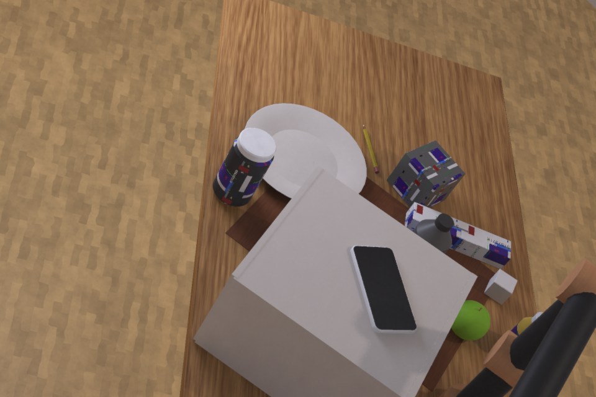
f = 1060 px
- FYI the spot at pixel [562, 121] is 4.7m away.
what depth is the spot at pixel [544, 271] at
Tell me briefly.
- 4.04m.
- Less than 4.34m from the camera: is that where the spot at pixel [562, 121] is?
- No
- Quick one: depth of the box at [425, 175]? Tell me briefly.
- 2.25m.
